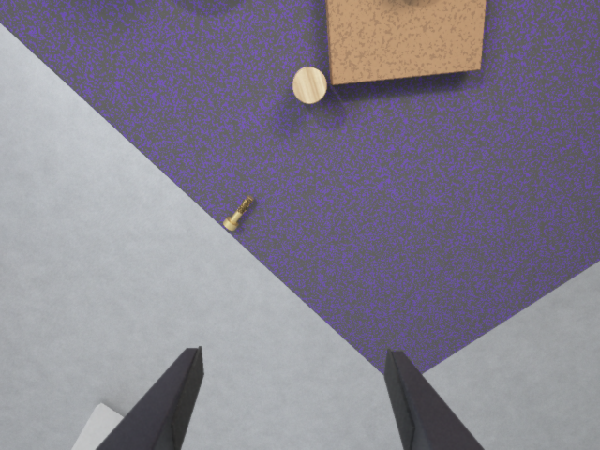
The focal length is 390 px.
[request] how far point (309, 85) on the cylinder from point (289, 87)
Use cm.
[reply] 4.6 cm.
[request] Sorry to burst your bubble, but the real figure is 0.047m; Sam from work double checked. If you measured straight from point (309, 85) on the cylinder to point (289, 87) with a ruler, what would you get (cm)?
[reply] 4.7 cm.
